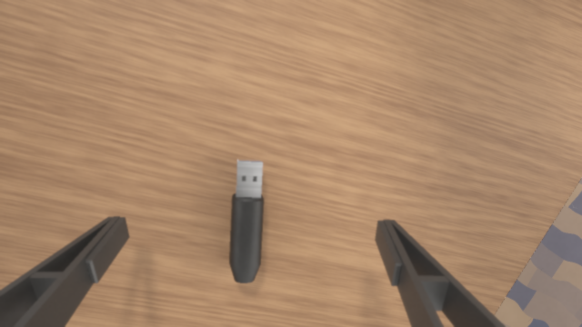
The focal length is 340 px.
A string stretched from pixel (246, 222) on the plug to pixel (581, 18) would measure 156mm.
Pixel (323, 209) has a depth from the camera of 127mm.
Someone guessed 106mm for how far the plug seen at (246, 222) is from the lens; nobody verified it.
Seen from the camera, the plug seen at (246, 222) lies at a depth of 109mm.
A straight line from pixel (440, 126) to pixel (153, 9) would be 110mm long.
